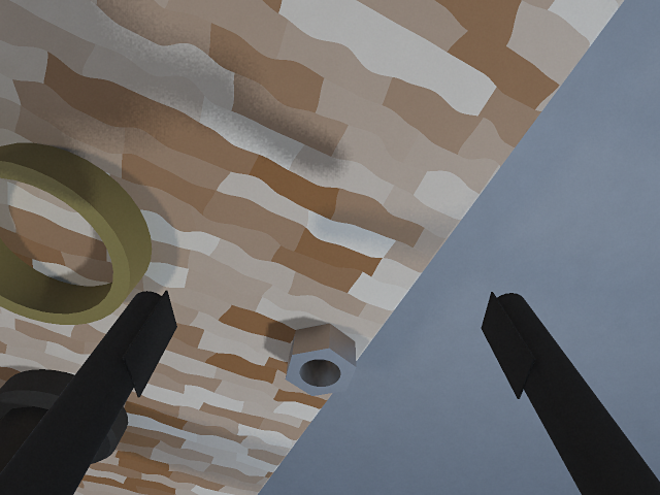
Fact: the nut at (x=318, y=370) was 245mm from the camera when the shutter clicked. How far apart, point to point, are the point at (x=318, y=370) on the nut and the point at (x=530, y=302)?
1376mm
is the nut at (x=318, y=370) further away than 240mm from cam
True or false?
True
